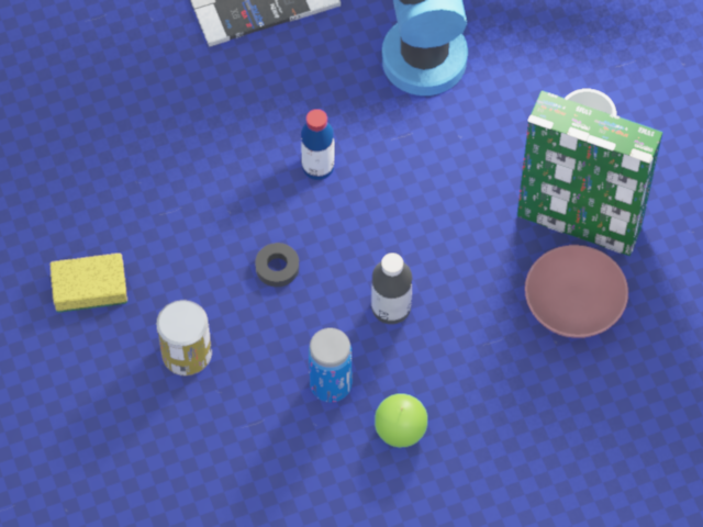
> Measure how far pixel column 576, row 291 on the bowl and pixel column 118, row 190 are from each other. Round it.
The distance is about 0.7 metres.
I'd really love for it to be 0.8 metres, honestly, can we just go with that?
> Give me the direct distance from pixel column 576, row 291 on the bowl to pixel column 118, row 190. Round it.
~0.7 metres
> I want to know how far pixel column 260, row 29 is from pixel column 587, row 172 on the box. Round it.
Just about 0.7 metres.
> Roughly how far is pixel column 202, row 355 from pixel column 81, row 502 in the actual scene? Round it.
About 0.3 metres.
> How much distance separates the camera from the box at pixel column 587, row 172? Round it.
3.4 metres.
